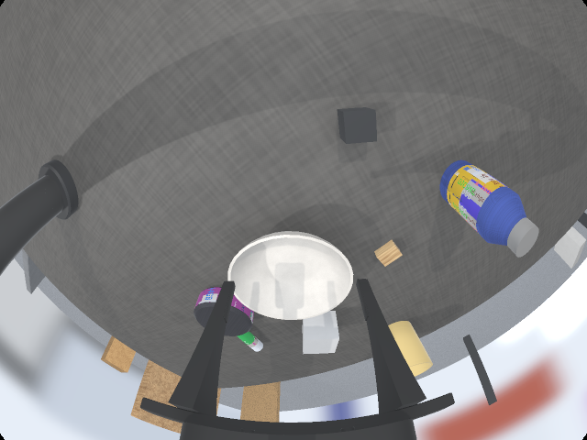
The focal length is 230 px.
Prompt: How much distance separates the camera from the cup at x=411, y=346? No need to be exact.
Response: 29 cm from the camera.

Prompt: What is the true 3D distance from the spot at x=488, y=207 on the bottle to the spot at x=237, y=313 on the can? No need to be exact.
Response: 30 cm or so.

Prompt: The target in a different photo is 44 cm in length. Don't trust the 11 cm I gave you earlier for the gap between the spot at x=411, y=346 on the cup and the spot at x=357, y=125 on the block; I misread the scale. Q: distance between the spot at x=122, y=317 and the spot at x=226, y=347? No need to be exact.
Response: Approximately 25 cm.

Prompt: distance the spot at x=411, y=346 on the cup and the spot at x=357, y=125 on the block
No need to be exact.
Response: The distance is about 34 cm.

